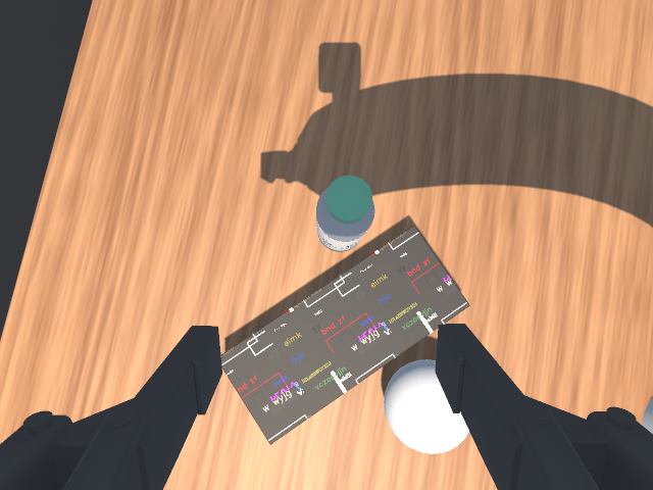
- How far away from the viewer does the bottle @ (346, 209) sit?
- 27.1 centimeters
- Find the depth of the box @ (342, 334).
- 36.5 centimeters
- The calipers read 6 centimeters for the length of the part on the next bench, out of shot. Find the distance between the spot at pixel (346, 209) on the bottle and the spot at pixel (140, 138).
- 26.2 centimeters
